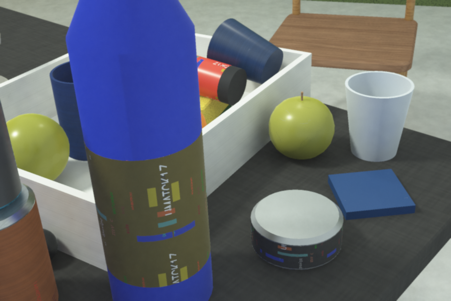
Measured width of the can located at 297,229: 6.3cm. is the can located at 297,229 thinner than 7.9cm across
yes
